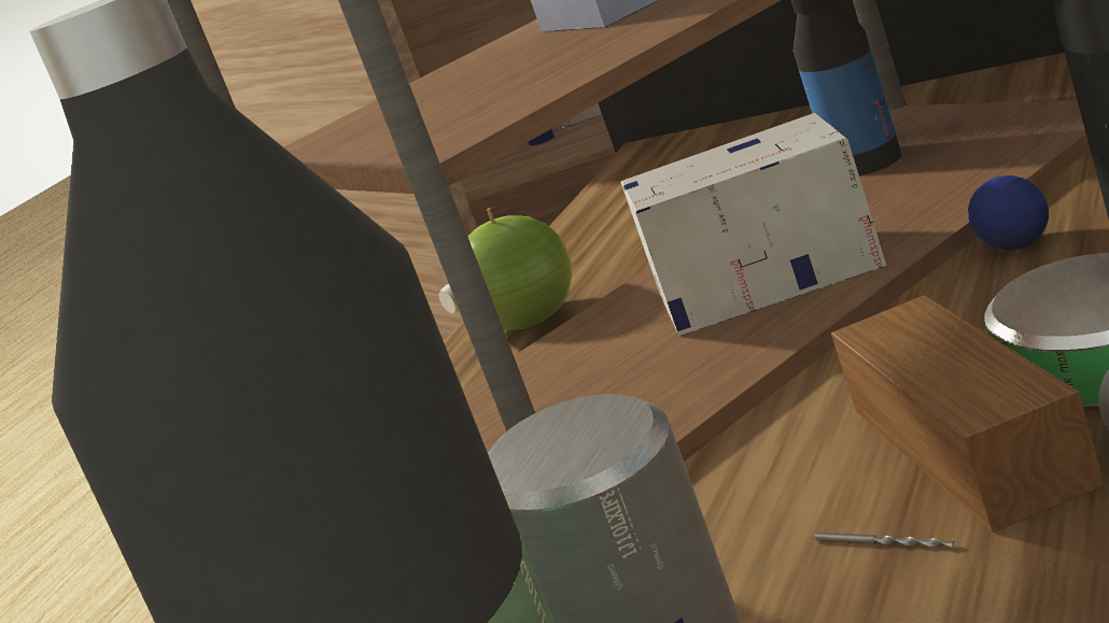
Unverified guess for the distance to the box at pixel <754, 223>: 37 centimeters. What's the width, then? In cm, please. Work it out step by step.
Distance from the camera ~ 74.8 cm
Edges: (648, 259), (862, 185)
Apparent size = sqrt((862 - 648)**2 + (259 - 185)**2) = 226 px
Focal length ~ 1380 px
Physical size = distance from the camera * apparent size / focal length = 74.8 * 226 / 1380 = 12.2 cm
